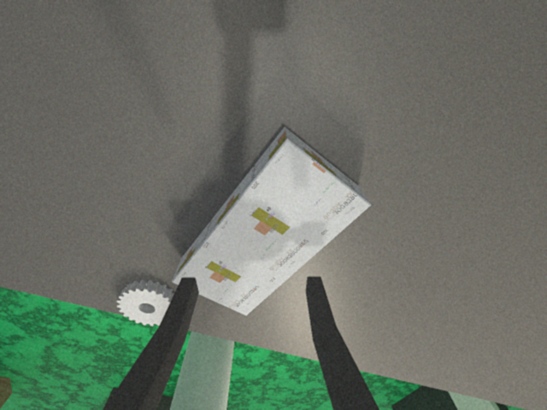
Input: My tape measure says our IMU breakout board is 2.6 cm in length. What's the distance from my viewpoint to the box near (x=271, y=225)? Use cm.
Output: The box near (x=271, y=225) is at a depth of 16.3 cm.
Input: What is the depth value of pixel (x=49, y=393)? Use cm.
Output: The range from the camera to pixel (x=49, y=393) is 170 cm.
